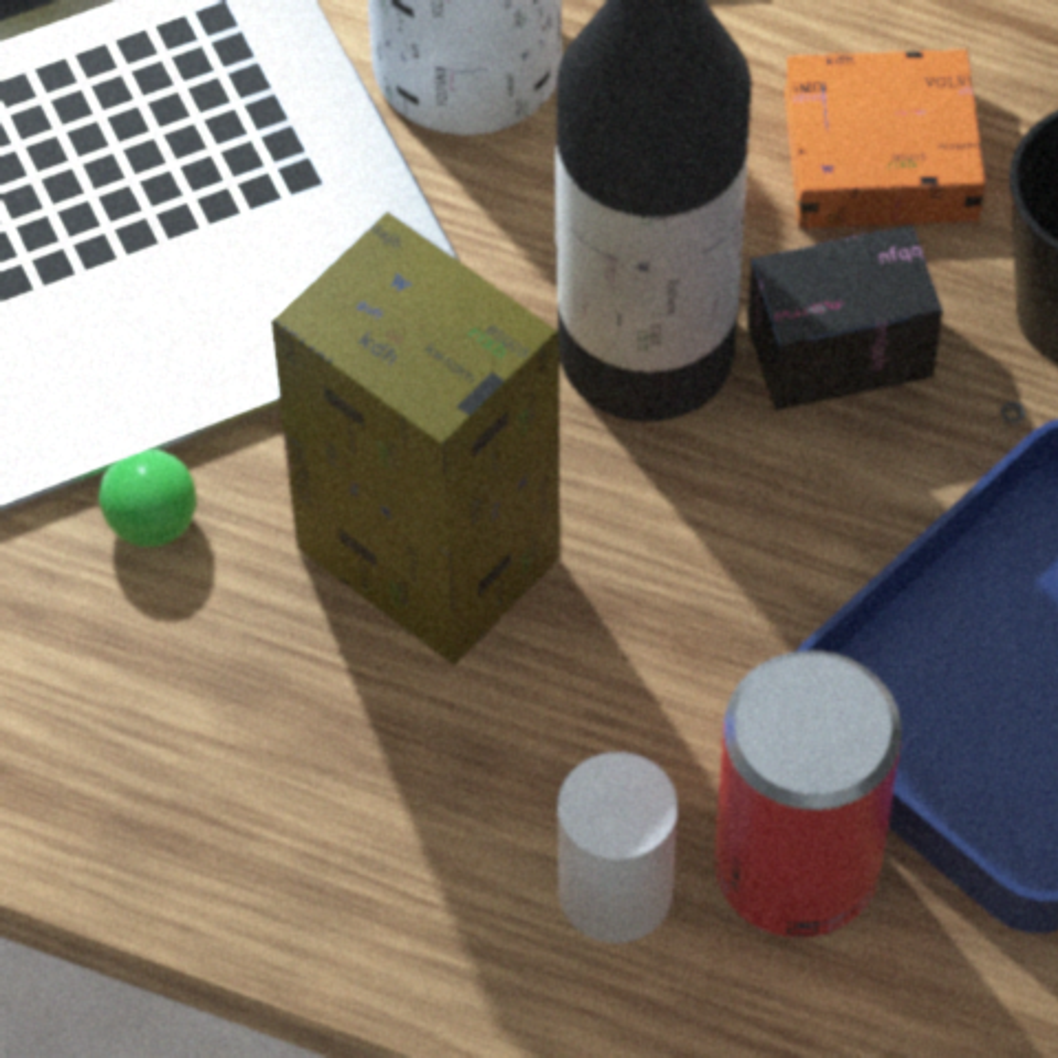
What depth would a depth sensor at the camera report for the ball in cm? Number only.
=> 158
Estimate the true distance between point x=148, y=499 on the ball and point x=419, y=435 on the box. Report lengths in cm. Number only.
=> 18
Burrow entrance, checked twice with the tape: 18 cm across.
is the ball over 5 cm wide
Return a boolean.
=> False
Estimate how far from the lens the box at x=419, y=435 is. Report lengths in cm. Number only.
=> 145
